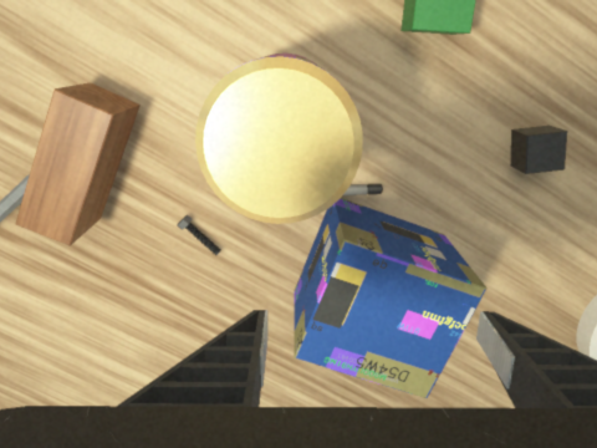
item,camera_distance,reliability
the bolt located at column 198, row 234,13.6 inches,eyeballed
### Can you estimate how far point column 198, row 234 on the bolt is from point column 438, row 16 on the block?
Approximately 7.6 inches.

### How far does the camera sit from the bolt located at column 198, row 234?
Approximately 12.9 inches.

